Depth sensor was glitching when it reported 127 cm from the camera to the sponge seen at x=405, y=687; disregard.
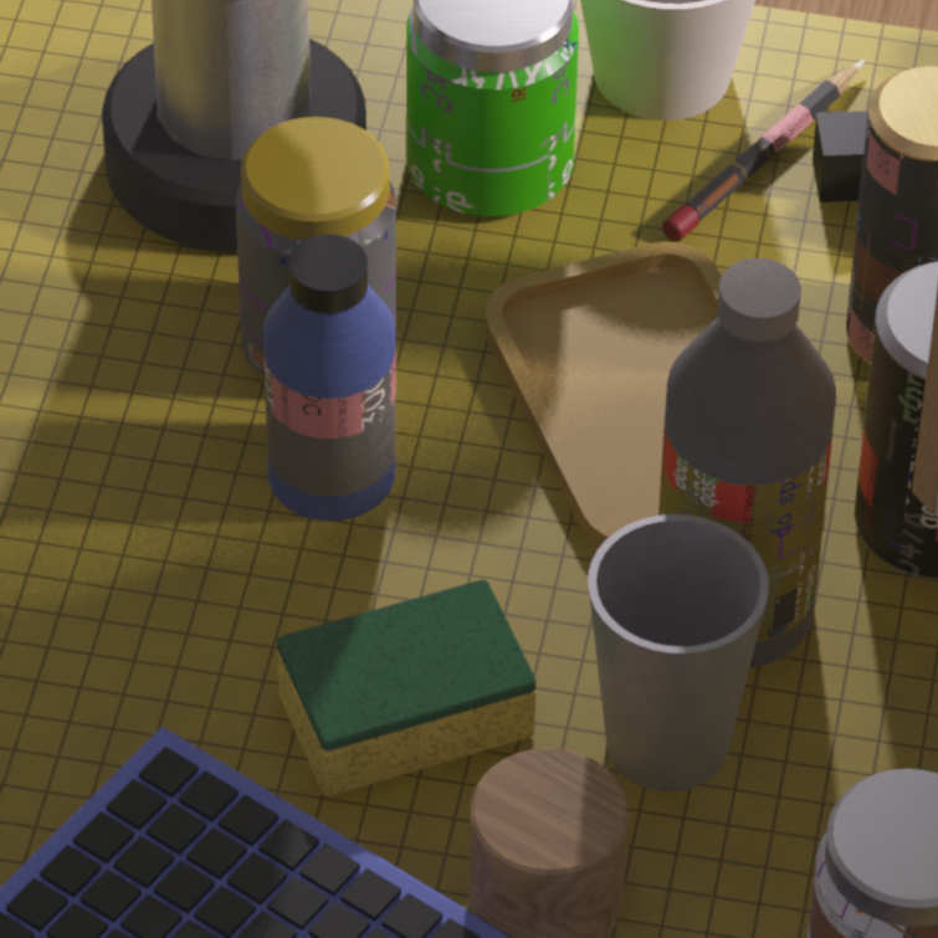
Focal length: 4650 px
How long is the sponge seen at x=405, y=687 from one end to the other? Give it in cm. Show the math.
Depth ≈ 176.2 cm
Opposite edges: (291, 719), (523, 652)
Size in the image = √((523 − 291)² + (719 − 652)²) = 241 px
Actual size = depth × size in the image / focal length = 176.2 × 241 / 4650 = 9.1 cm
